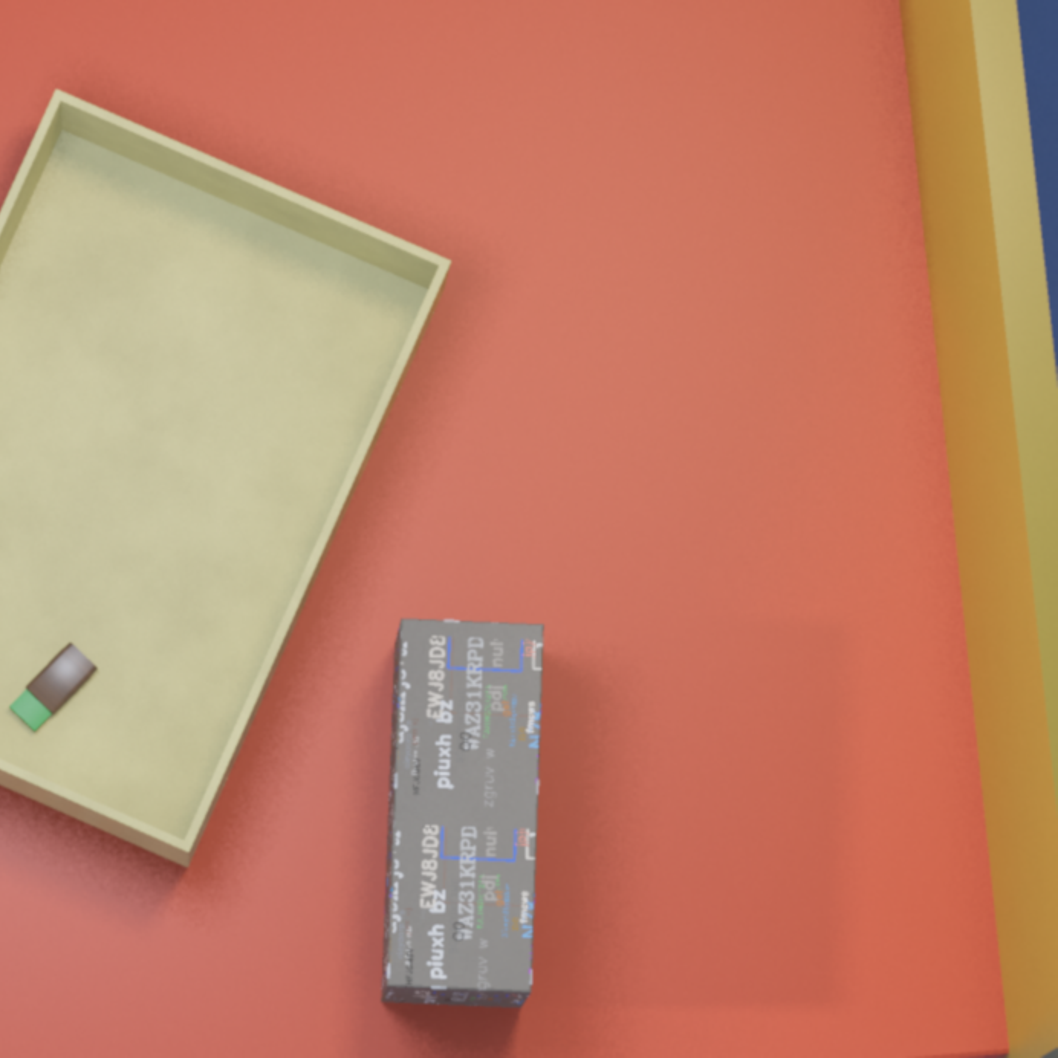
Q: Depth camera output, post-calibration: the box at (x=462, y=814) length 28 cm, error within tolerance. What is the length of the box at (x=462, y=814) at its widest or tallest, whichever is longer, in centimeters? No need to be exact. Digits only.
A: 28
